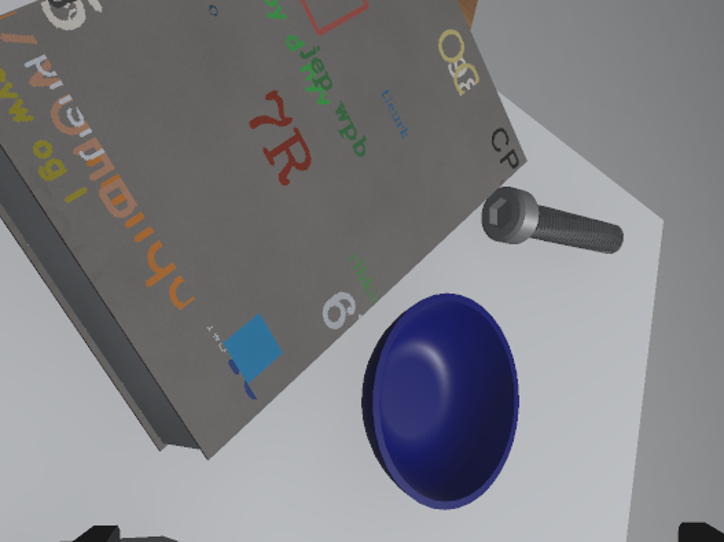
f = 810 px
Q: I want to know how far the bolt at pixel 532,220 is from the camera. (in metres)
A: 0.35
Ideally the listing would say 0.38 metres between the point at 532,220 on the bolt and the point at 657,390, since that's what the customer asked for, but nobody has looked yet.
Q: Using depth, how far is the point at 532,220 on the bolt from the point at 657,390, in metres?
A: 1.605
